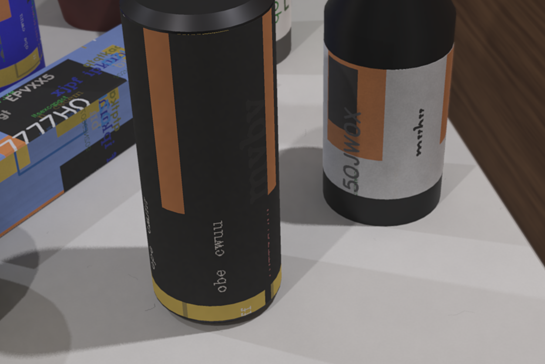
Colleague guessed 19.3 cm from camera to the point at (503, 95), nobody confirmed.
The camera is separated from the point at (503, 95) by 93.6 cm.
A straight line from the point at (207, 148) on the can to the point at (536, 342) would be 14.9 cm long.
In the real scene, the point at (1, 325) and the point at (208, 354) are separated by 8.5 cm, point to point.
